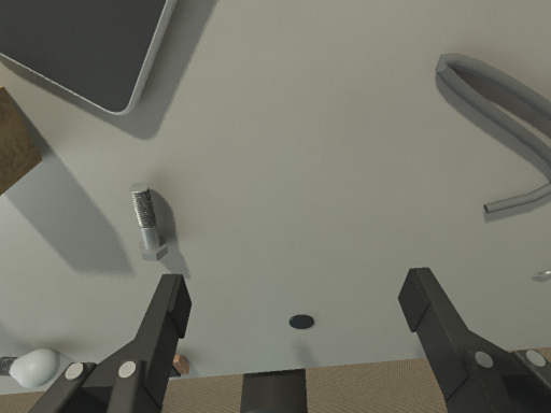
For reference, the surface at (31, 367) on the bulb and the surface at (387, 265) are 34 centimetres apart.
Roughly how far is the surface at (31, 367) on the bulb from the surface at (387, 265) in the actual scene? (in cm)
Using the given value, 34 cm.
